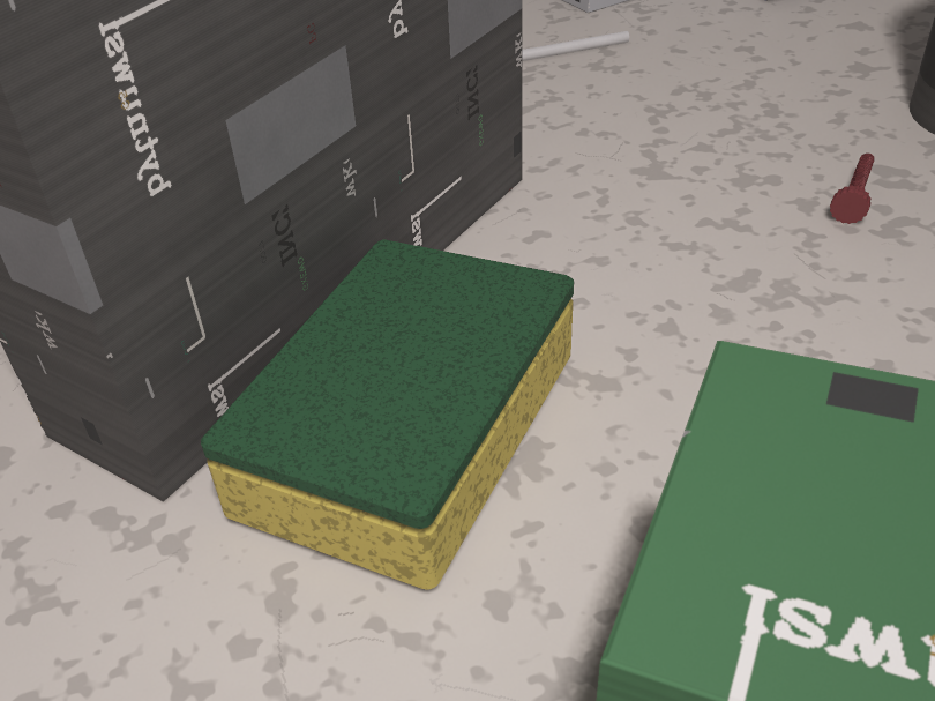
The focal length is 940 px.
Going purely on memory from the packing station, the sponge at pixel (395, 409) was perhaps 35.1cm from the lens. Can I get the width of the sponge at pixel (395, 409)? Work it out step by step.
Distance from the camera ≈ 25.4 cm
Edge pixels: (293, 336), (509, 461)
Size in pixels = √((509 − 293)² + (461 − 336)²) = 250 px
True size = distance from the camera × size in pixels ÷ focal length = 25.4 × 250 ÷ 940 = 6.8 cm
